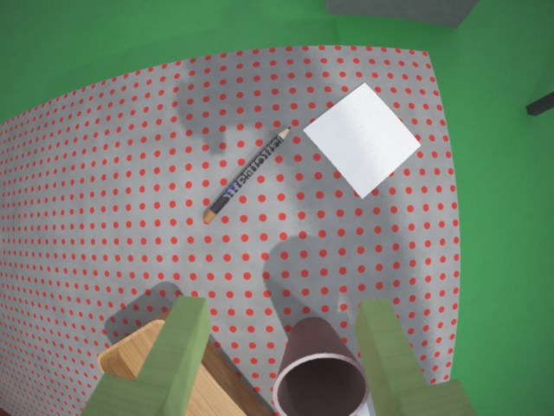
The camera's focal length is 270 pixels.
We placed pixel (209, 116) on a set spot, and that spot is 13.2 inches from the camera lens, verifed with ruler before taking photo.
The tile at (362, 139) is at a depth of 12.6 inches.
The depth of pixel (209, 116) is 13.2 inches.
